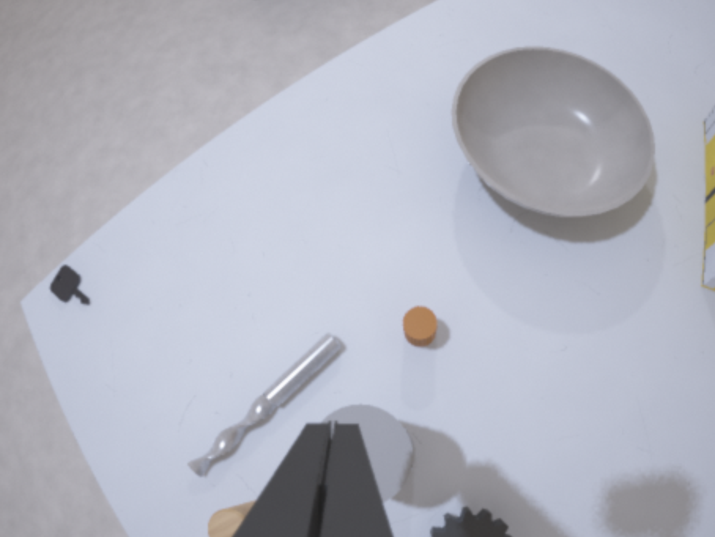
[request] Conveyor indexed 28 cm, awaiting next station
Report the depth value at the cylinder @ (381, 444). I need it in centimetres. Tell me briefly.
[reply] I'd estimate 19.3 cm.
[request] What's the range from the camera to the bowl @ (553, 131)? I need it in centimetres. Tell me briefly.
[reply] Somewhere near 31.7 cm.
